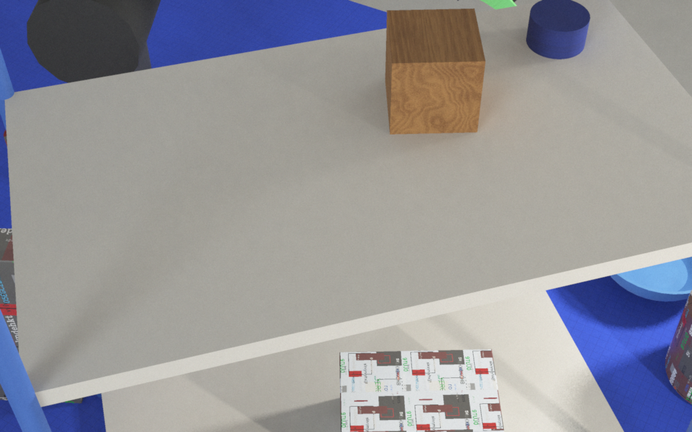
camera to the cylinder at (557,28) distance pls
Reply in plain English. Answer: I'd estimate 621 millimeters.
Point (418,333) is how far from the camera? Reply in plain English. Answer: Estimated at 876 millimeters.
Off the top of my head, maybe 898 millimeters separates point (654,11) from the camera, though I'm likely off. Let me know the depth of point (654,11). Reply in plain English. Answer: It's about 2437 millimeters away.
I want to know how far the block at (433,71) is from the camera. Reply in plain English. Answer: Its depth is about 550 millimeters.
